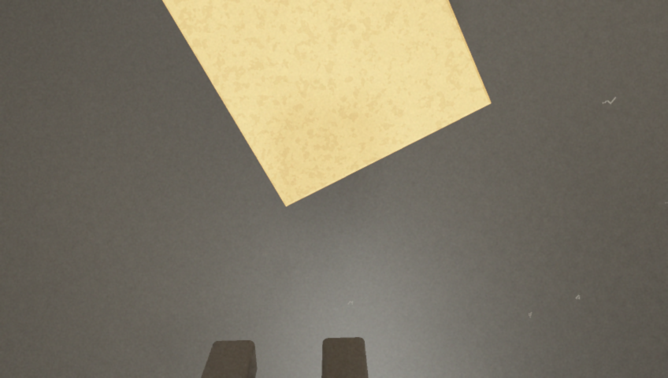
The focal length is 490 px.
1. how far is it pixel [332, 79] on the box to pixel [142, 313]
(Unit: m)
0.156m
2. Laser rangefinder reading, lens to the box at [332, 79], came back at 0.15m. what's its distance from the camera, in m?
0.15m
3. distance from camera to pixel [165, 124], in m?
0.203m
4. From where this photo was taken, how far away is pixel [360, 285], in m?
0.23m
